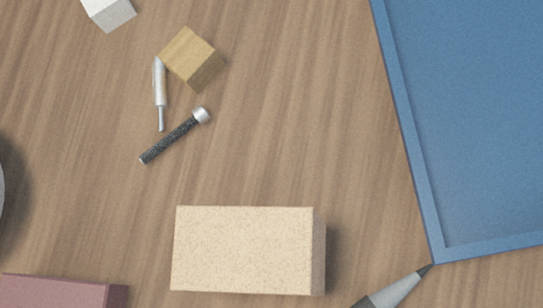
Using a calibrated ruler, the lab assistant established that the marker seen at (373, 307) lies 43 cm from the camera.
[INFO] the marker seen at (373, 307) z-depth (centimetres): 43
